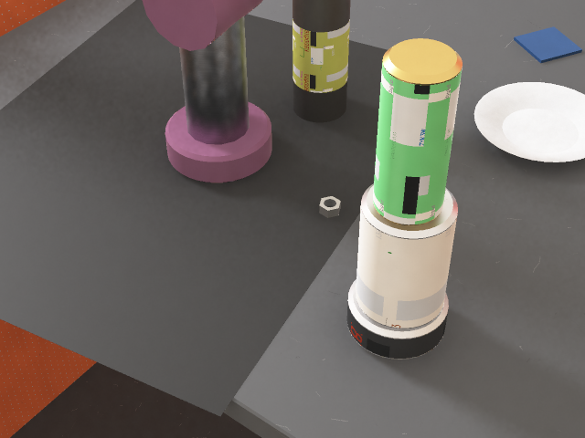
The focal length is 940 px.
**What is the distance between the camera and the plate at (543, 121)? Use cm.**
103.3

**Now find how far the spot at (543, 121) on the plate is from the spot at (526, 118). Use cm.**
1.9

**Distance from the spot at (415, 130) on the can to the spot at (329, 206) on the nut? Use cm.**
30.6

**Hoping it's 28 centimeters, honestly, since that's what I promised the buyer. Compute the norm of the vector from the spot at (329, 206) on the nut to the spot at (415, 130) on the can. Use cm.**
30.6

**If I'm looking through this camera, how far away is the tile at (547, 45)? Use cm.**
114.6

